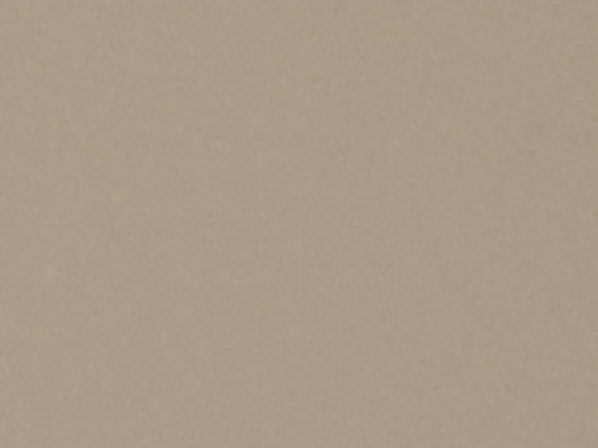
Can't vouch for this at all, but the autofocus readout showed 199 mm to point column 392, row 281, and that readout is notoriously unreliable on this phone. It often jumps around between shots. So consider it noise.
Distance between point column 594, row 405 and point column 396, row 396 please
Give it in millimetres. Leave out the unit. 28
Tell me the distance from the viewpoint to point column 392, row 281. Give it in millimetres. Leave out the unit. 246
